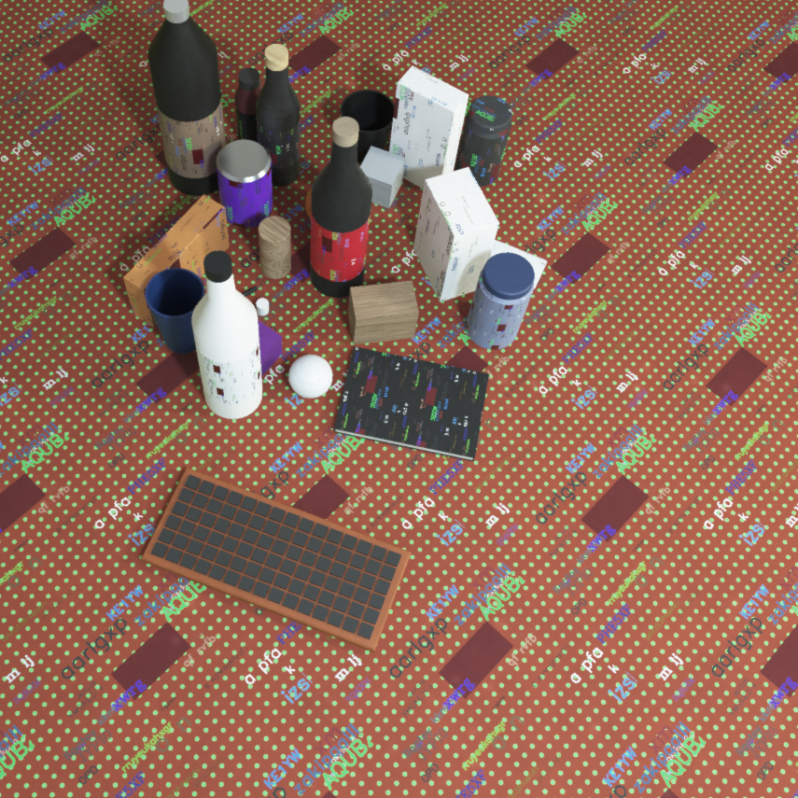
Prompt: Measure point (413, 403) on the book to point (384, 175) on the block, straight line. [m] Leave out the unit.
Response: 0.34

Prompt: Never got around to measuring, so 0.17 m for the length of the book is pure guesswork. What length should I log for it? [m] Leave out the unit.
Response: 0.18

